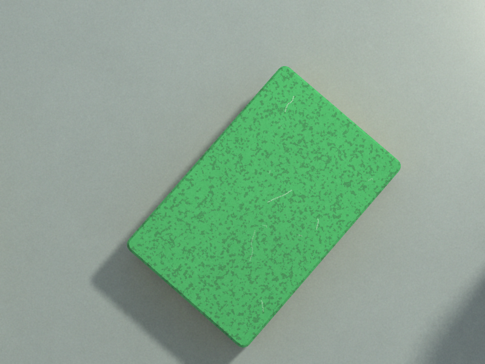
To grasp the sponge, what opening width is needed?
7.1 cm

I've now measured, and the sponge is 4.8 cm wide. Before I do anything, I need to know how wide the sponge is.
4.8 cm

